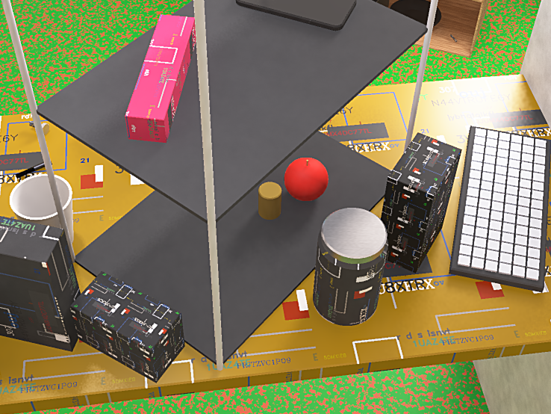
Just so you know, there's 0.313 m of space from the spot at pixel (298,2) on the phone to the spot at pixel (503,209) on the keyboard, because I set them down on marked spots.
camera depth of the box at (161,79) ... 0.71 m
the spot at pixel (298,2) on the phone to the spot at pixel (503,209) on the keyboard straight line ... 0.313 m
